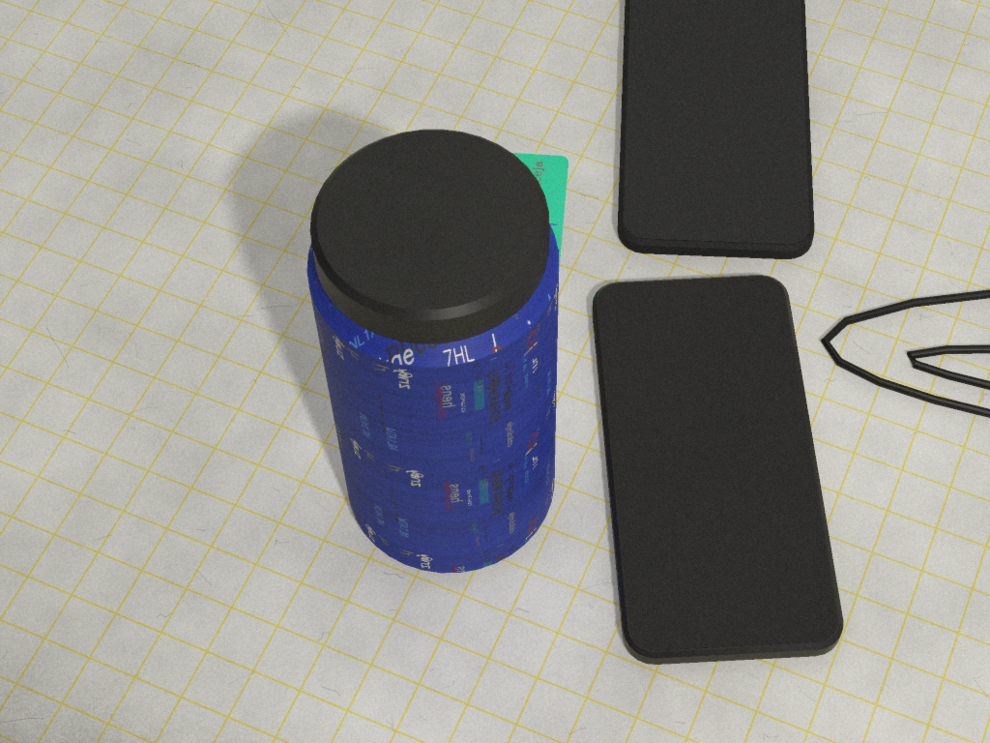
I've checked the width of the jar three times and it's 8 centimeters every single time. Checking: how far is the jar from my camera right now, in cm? 55.6
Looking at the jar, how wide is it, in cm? 8
